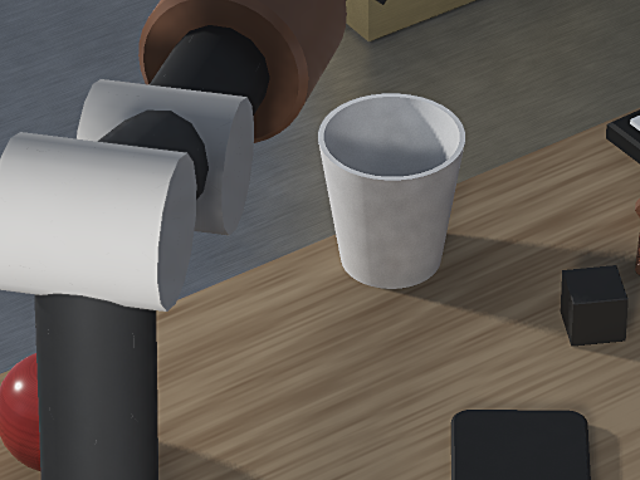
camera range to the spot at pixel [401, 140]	1.862 metres
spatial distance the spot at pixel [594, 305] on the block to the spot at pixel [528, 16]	1.67 metres
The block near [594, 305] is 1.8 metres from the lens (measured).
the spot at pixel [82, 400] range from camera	1.147 metres
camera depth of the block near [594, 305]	1.8 metres
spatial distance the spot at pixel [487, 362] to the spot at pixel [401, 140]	0.142 metres
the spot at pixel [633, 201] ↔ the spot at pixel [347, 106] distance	0.182 metres
